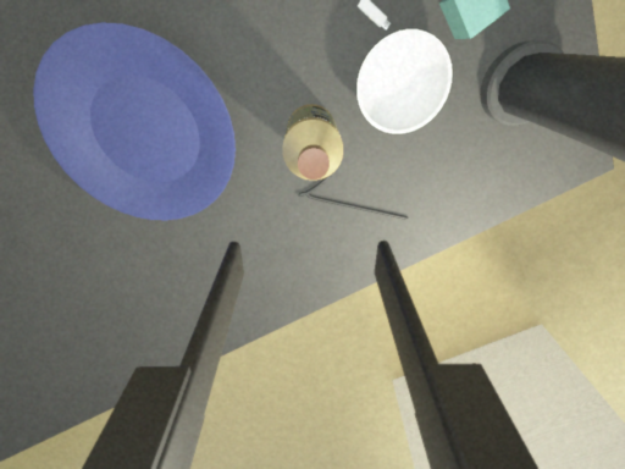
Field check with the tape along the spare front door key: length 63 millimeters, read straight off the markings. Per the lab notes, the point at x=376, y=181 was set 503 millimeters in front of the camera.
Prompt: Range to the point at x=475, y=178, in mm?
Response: About 504 millimeters.

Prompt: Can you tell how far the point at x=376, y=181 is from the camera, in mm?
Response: 503 millimeters.

